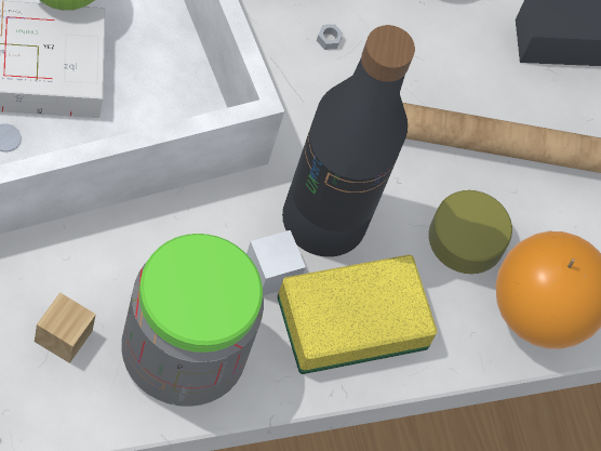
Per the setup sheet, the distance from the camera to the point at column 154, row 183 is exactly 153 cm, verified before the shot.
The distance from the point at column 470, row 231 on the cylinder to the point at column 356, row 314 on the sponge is 11 cm.
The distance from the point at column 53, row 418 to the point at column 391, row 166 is 27 cm.
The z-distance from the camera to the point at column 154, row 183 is 153 cm.
